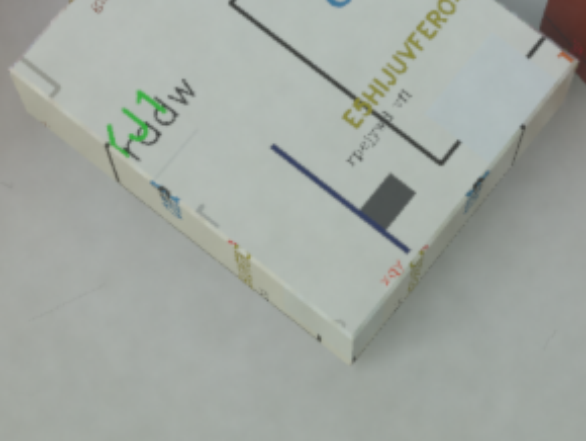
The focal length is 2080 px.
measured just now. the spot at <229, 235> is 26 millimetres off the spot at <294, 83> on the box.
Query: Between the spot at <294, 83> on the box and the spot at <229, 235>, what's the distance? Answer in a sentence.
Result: From the spot at <294, 83> on the box to the spot at <229, 235> it is 26 millimetres.
